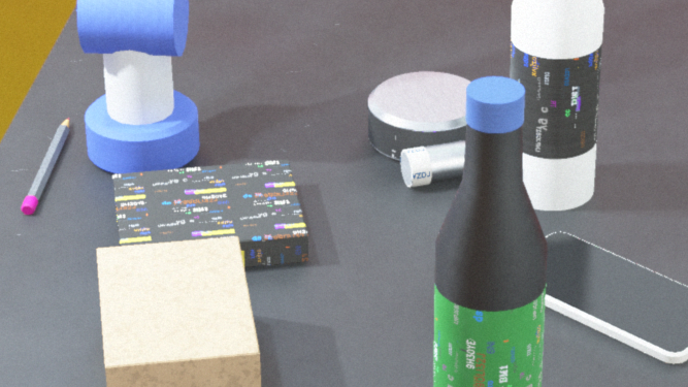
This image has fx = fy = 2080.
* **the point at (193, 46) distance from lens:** 1.624 m
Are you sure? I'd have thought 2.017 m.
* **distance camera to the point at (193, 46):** 1.624 m
